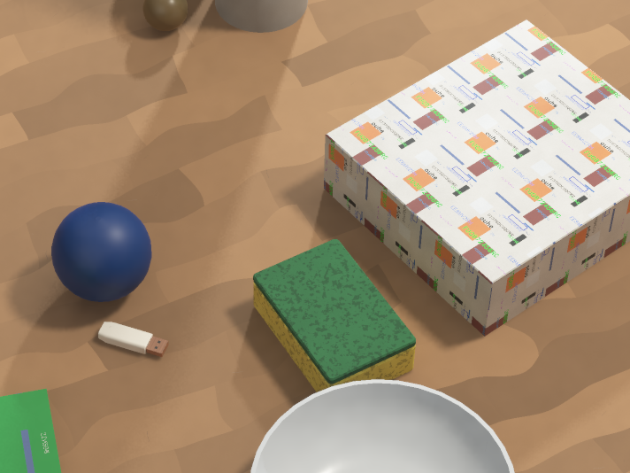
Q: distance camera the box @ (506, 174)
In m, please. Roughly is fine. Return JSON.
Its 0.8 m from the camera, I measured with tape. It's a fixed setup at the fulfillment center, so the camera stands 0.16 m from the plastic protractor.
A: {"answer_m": 0.8}
